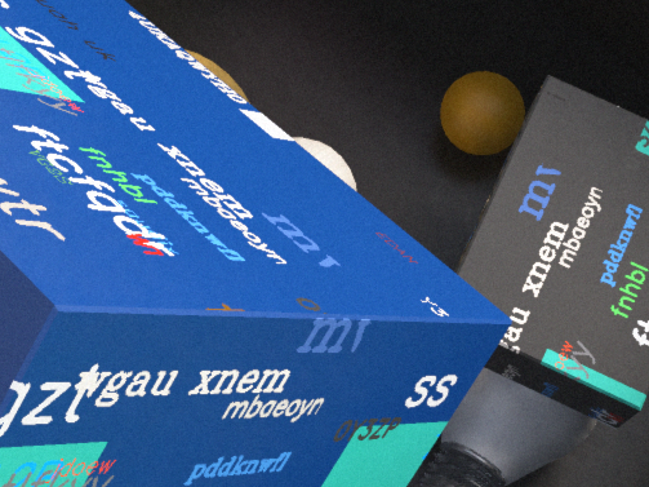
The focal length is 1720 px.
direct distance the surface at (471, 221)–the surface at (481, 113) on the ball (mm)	42
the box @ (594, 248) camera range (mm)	538
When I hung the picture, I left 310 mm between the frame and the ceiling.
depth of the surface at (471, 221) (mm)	630
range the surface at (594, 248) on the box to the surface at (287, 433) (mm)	194
